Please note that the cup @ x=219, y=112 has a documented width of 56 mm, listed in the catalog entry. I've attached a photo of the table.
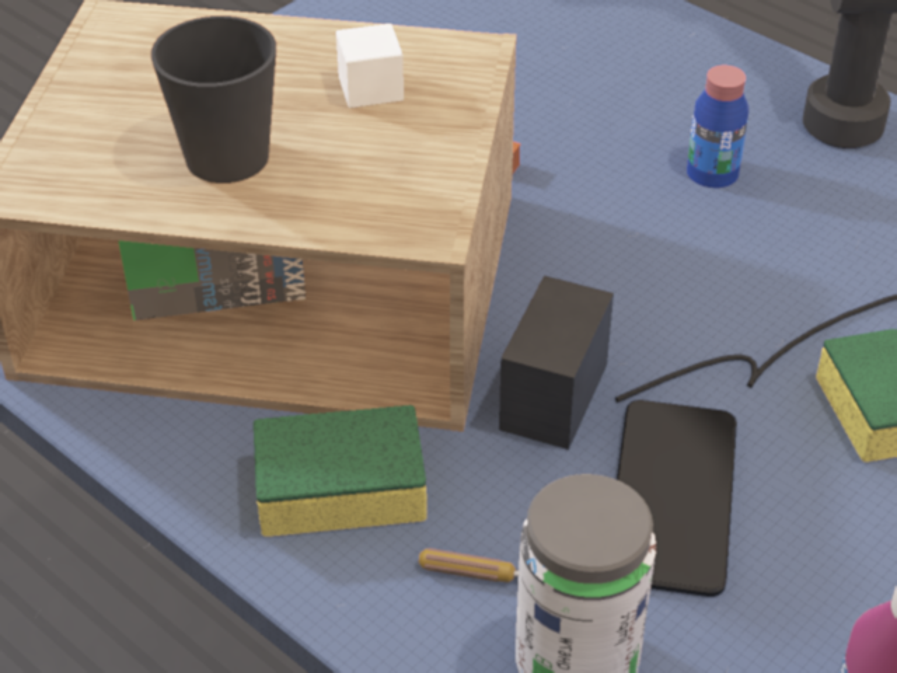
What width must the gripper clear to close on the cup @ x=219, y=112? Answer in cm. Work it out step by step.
Real span = 5.6 cm (your figure)
Answer: 5.6 cm
